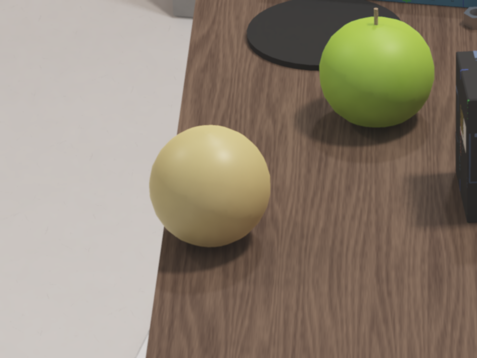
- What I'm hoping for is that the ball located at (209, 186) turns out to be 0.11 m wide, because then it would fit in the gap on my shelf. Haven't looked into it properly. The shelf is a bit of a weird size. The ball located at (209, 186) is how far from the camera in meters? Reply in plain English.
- Depth: 1.45 m.
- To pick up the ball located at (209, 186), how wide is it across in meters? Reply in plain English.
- About 0.07 m.
